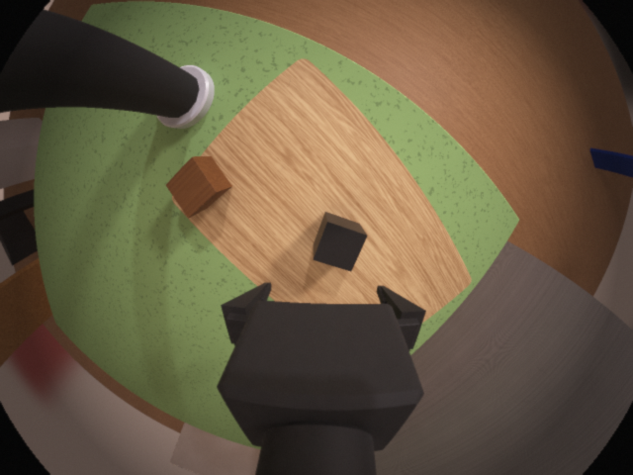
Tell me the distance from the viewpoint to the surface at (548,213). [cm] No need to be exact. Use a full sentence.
The surface at (548,213) has a depth from the camera of 97 cm.
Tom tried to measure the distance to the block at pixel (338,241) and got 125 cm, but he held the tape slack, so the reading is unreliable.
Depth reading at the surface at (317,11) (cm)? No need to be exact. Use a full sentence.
The surface at (317,11) is at a depth of 64 cm.
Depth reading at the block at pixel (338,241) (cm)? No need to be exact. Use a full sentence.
Measured from the camera, the block at pixel (338,241) is 25 cm away.
